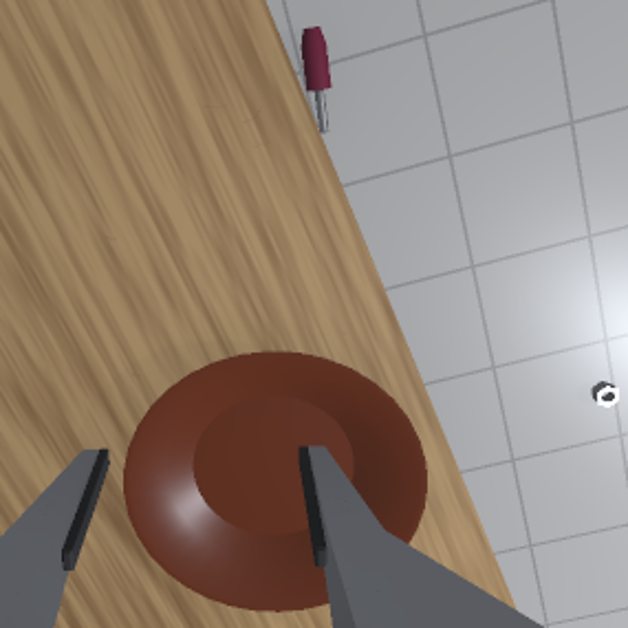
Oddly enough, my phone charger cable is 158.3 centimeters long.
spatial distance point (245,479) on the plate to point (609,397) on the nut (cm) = 17.7
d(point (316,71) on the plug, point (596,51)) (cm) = 11.6
